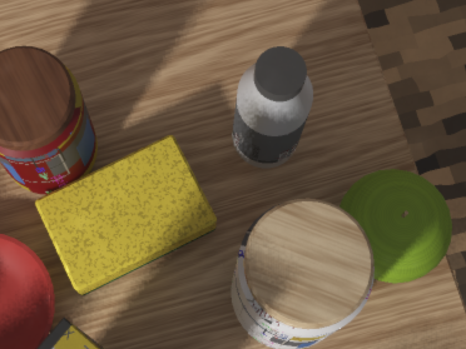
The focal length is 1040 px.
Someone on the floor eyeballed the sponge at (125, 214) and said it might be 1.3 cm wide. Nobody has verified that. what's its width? 7.1 cm
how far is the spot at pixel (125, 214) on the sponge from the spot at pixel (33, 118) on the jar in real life 11.8 cm
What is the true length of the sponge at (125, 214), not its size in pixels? 10.4 cm
